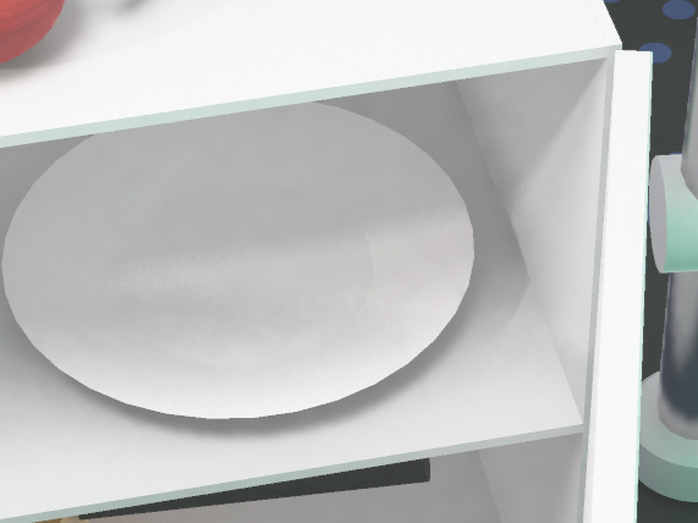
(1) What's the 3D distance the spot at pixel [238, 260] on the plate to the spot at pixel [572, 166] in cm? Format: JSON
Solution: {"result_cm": 19.6}
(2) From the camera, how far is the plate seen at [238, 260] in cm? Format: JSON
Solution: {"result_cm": 119.8}
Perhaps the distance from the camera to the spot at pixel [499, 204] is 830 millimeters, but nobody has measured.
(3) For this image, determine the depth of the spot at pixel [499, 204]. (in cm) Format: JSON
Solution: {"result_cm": 122.8}
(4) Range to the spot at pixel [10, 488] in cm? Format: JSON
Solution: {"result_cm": 110.3}
